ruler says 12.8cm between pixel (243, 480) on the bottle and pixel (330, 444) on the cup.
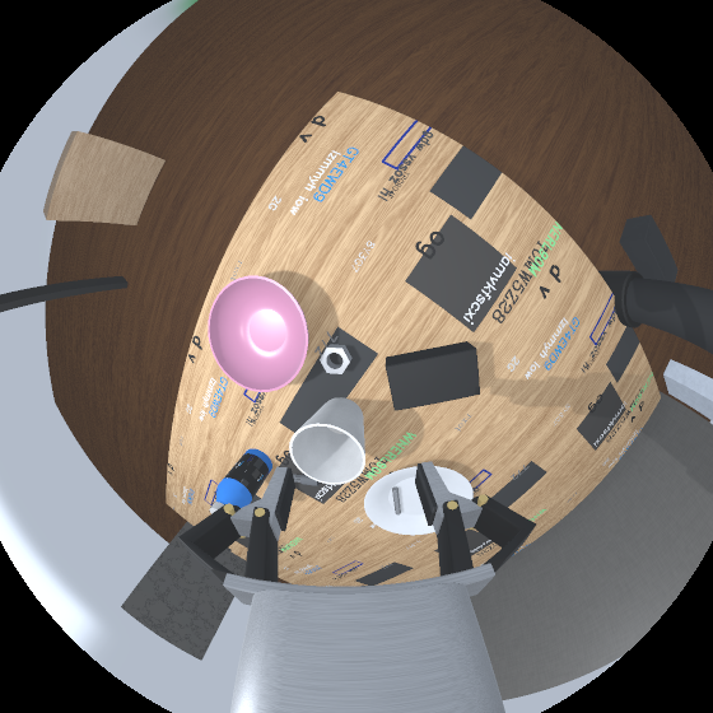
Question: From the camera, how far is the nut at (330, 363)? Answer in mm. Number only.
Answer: 274

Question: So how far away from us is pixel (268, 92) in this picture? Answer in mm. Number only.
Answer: 673

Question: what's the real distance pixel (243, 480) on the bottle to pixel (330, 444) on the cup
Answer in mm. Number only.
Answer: 128

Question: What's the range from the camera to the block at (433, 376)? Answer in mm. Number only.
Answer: 232

